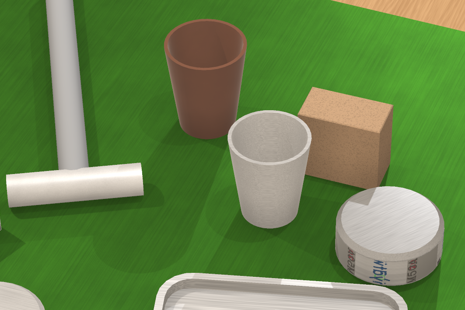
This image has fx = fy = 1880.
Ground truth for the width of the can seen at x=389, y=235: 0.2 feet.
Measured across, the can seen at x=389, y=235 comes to 0.2 feet.
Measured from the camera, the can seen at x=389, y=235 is 3.5 feet away.
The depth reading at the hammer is 3.7 feet.
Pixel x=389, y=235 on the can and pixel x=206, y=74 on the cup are 0.5 feet apart.
